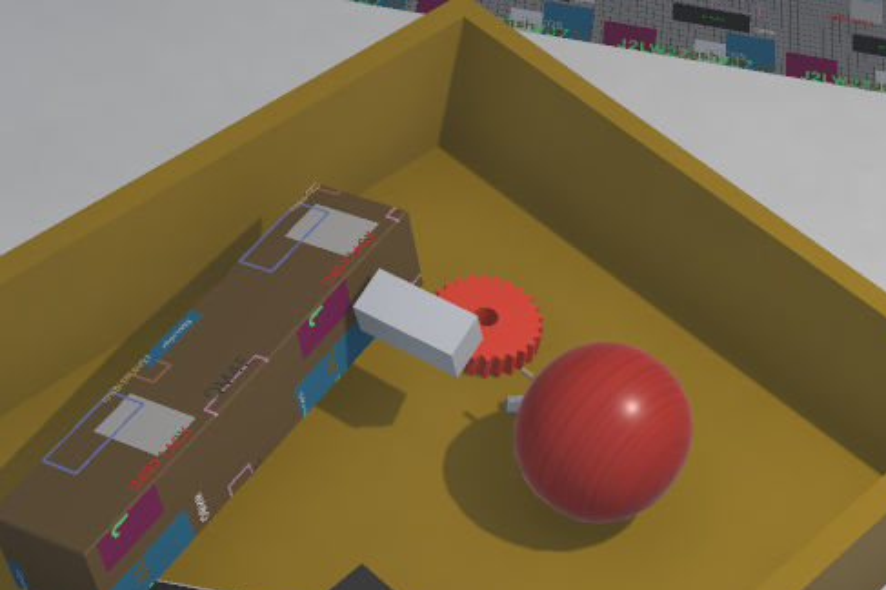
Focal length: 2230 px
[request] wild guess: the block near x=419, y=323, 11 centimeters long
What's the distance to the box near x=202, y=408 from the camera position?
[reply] 81 centimeters
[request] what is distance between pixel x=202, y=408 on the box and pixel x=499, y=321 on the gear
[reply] 16 centimeters
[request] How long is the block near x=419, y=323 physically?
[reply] 5 centimeters
